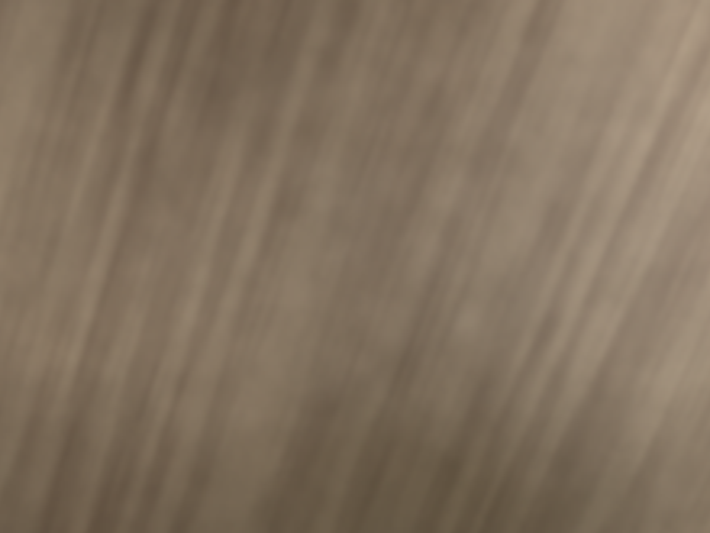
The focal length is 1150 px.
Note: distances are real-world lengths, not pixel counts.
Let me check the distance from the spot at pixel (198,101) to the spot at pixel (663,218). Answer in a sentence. Between the spot at pixel (198,101) and the spot at pixel (663,218), the distance is 3.9 centimetres.
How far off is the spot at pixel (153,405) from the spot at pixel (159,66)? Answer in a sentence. A straight line from the spot at pixel (159,66) to the spot at pixel (153,405) would be 2.8 centimetres long.
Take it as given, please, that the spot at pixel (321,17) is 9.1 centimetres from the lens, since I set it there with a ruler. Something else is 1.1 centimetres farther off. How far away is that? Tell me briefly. That comes to 10.2 centimetres.
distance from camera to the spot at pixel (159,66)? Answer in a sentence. The camera sees the spot at pixel (159,66) at a depth of 9.2 centimetres.
